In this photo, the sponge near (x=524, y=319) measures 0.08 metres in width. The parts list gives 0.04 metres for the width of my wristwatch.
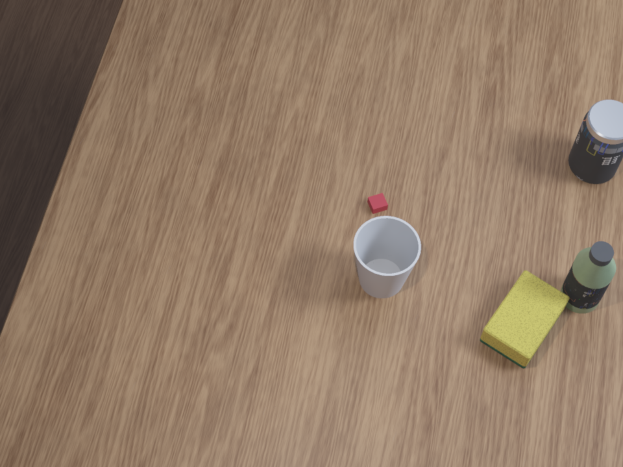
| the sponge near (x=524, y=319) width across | 0.08 metres |
